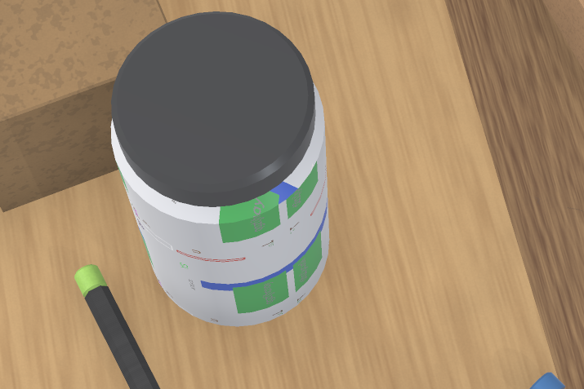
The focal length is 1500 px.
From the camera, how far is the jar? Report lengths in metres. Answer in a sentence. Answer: The camera is 0.453 m from the jar.
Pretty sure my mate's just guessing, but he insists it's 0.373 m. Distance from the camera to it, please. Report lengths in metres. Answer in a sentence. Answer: The depth is 0.453 m.
